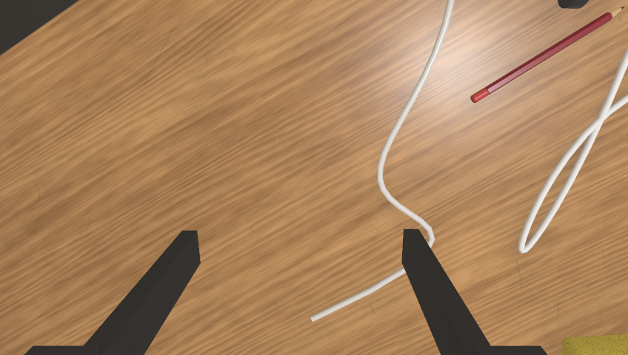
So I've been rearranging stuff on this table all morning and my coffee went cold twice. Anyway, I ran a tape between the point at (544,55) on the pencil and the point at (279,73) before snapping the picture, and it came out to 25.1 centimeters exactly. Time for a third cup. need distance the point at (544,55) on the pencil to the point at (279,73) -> 25.1 centimeters
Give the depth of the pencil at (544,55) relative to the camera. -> about 35.4 centimeters
